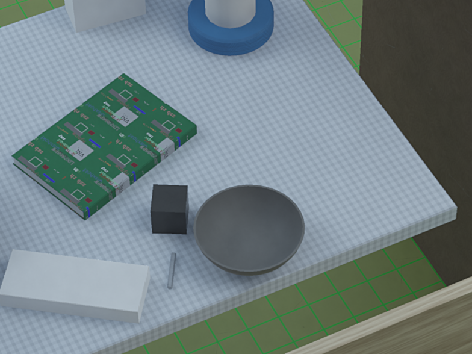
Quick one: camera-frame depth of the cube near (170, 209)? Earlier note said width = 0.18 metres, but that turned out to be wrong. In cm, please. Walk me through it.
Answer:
True size ≈ 5.1 cm
Edge pixels: (150, 209), (188, 209)
Size in pixels = 188 - 150 = 38 px
Focal length ≈ 1840 px
Distance = focal length * true size / size in pixels = 1840 * 5.1 / 38 = 246.9 cm
